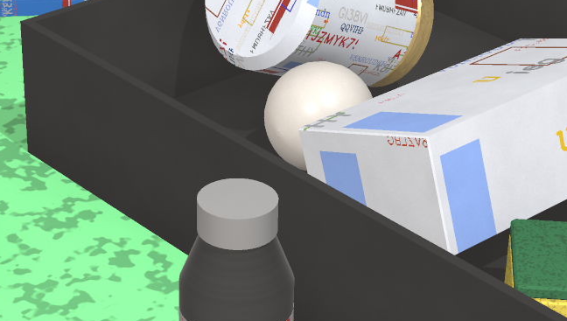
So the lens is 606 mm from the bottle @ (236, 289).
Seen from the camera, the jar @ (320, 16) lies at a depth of 830 mm.
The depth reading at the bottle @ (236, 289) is 606 mm.
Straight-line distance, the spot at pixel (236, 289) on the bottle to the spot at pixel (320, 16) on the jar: 255 mm.
